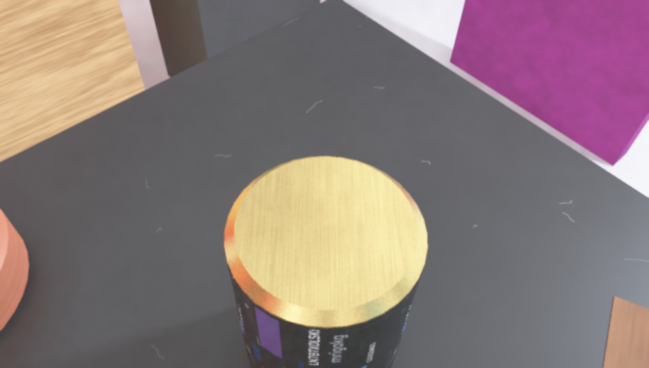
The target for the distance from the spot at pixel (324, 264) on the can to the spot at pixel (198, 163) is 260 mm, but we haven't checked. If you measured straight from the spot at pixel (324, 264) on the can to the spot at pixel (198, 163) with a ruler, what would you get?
Around 194 mm
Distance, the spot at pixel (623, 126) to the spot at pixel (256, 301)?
Around 1469 mm
